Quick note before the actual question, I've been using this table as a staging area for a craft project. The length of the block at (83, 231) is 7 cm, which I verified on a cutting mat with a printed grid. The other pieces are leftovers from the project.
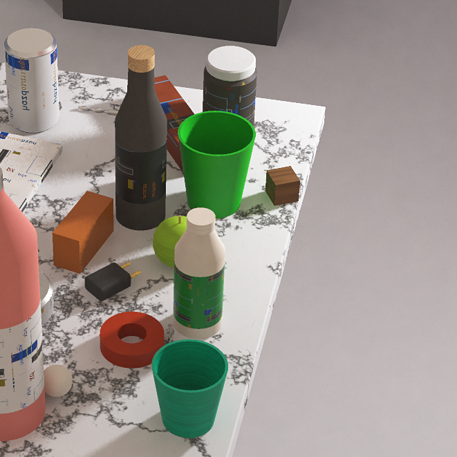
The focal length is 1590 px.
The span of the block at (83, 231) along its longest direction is 7 cm.
